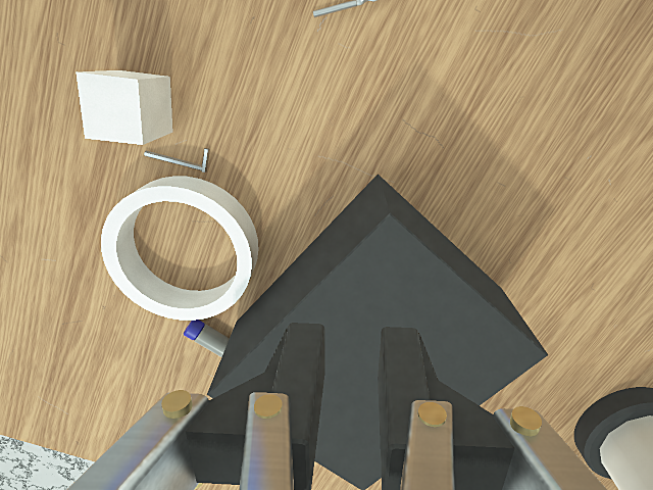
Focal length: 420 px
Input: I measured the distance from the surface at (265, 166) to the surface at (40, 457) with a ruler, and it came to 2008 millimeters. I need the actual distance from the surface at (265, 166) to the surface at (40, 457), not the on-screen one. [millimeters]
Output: 2008 millimeters
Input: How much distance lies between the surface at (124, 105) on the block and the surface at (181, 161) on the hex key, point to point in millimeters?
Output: 64 millimeters
